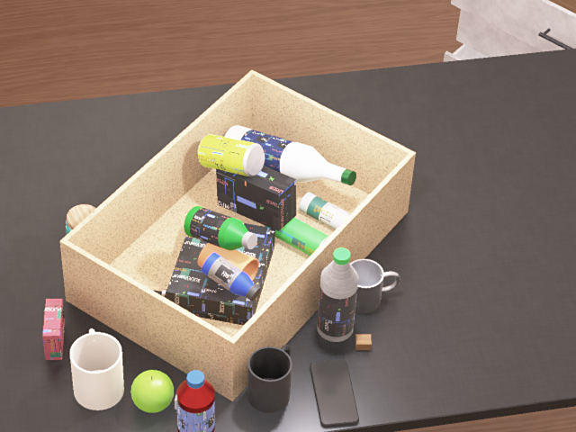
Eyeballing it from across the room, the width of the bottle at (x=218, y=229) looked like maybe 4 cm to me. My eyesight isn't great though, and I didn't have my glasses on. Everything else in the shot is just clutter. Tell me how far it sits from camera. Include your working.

Physical span ≈ 5.9 cm
Edges: (215, 244), (226, 215)
Span in the image = sqrt((226 - 215)^2 + (244 - 215)^2) = 31 px
Focal length ≈ 1580 px
Distance from the camera = focal length * physical span / span in the image = 1580 * 5.9 / 31 = 300.7 cm
